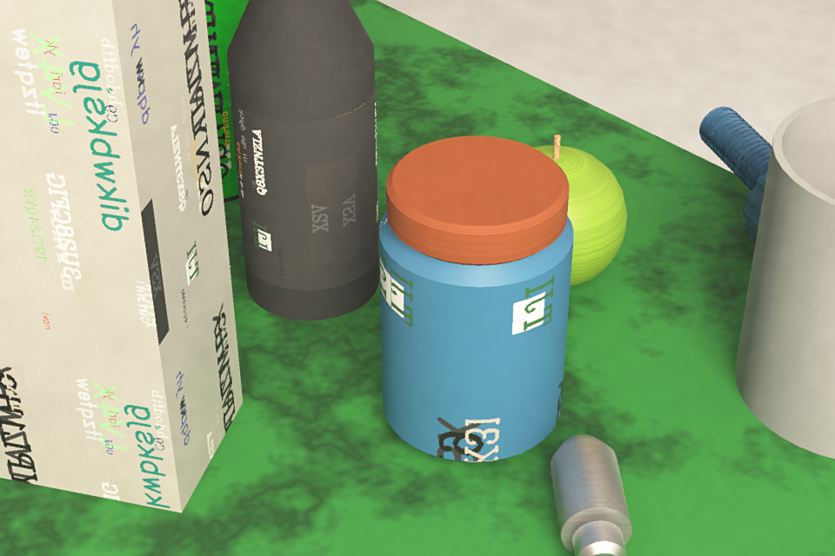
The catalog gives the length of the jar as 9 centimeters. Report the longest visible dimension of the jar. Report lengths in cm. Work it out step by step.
Actual span = 9.0 cm (from the question)
Answer: 9.0 cm
